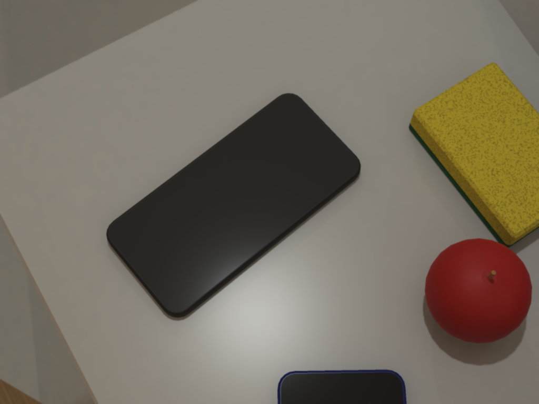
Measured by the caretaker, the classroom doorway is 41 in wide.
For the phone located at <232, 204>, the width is 3 in.
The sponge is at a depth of 22 in.
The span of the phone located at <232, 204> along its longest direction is 6.2 in.
